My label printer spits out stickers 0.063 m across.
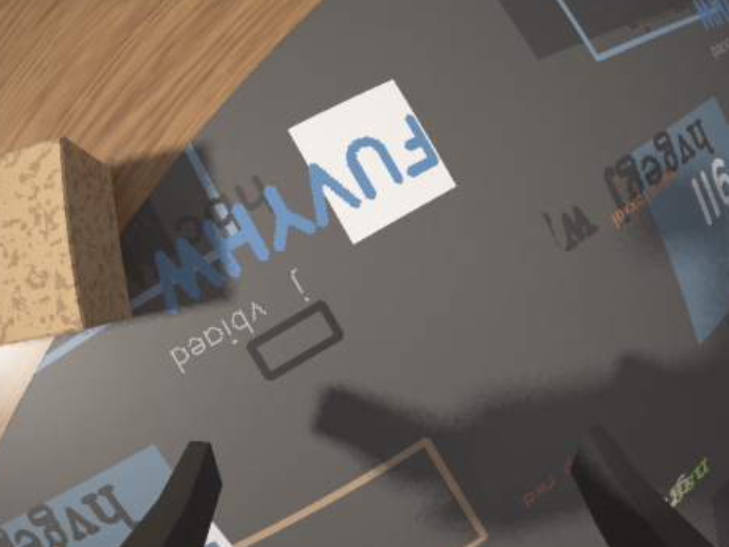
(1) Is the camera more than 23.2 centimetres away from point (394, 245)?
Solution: No.
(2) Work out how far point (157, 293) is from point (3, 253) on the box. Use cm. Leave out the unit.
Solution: 5.7
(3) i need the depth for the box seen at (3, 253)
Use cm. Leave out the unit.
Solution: 10.1
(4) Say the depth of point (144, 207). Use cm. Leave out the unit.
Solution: 14.9
